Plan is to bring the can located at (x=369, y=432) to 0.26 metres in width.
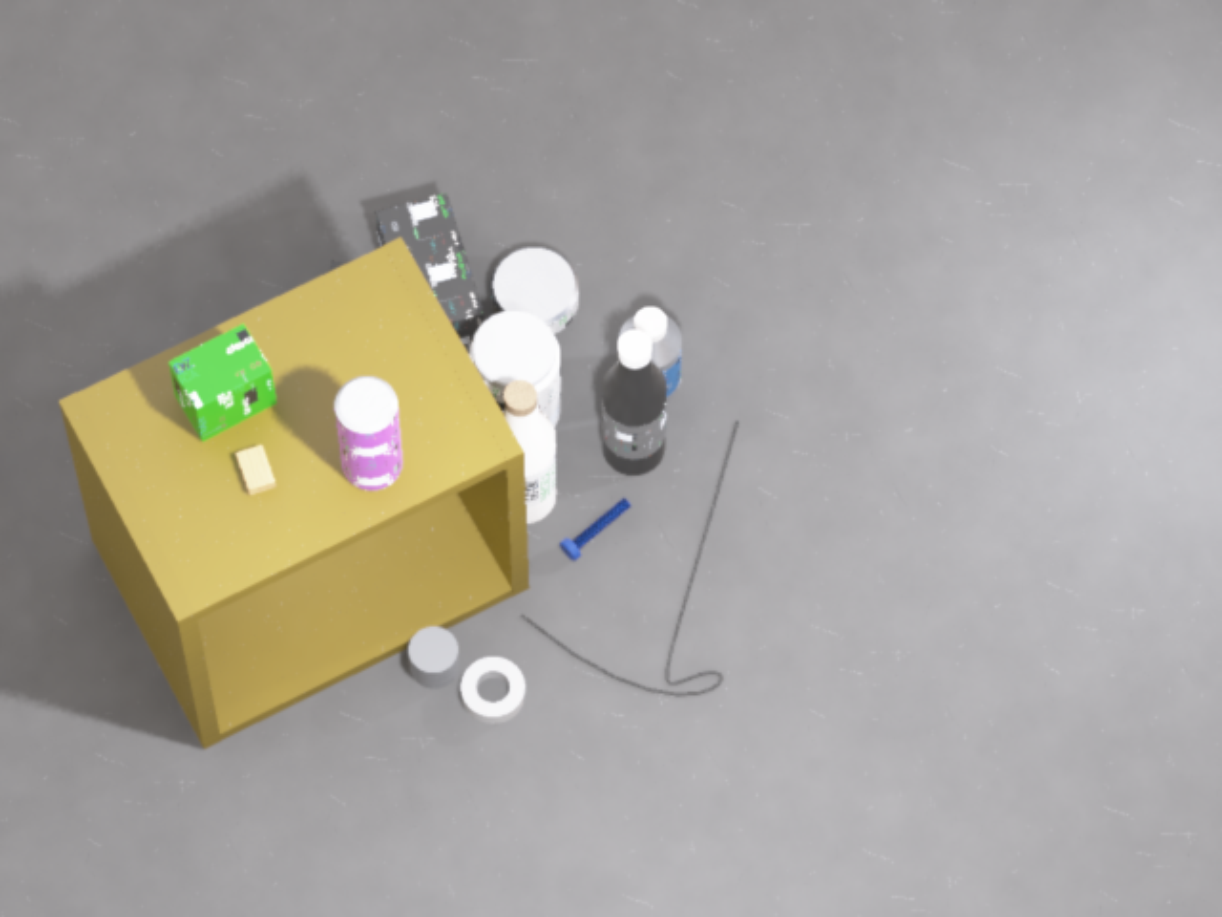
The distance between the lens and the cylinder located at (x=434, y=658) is 4.76 metres.
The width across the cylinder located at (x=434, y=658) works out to 0.04 metres.
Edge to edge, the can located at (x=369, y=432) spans 0.05 metres.
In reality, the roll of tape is 0.06 metres wide.
